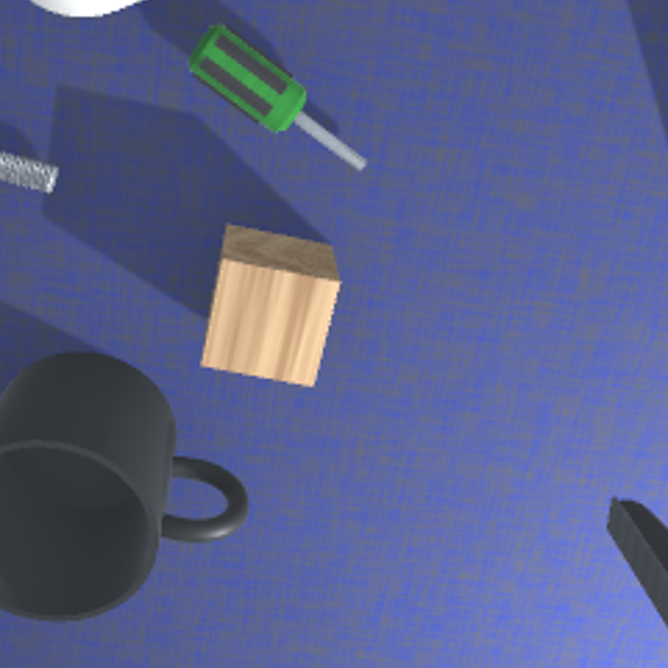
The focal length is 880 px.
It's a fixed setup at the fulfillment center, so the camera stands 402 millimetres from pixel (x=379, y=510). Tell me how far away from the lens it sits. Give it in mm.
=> 402 millimetres
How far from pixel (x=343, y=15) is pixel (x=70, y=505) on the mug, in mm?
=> about 235 millimetres
